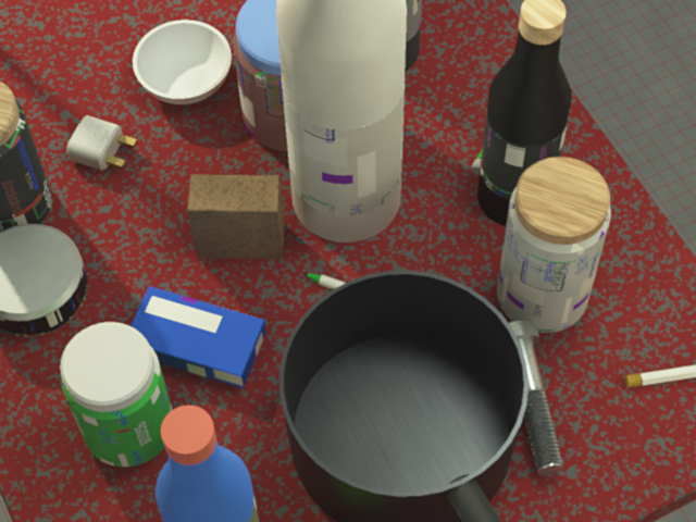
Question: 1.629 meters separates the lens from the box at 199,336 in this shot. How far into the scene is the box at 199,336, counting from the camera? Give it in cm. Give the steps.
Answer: Distance = 162.9 cm, as given
So the depth is 162.9 cm.
